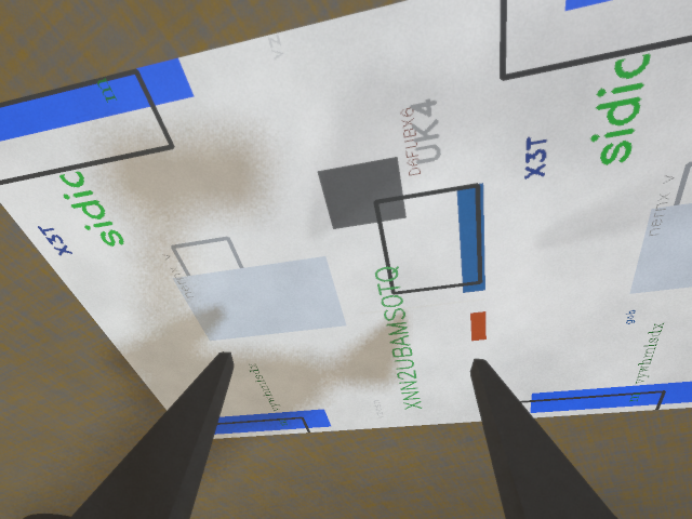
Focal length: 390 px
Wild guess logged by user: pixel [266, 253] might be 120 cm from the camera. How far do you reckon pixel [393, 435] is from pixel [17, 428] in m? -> 0.249
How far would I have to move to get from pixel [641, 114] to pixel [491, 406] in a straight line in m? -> 0.103
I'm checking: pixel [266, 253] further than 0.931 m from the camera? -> no
